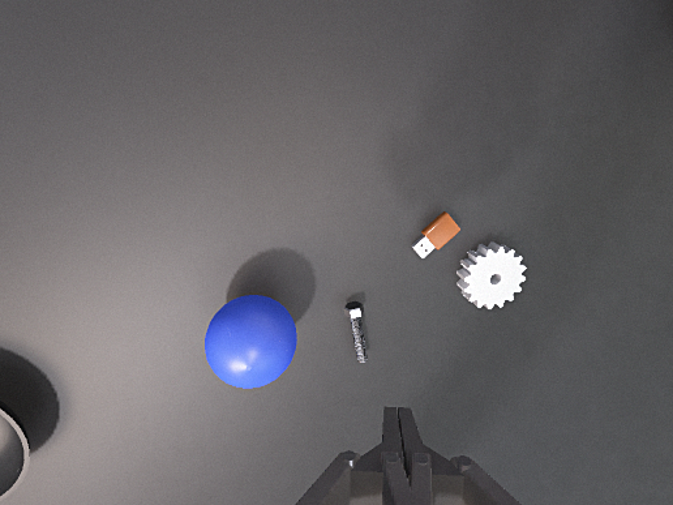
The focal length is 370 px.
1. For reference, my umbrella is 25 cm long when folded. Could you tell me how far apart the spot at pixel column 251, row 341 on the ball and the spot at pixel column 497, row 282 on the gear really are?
approximately 18.1 cm
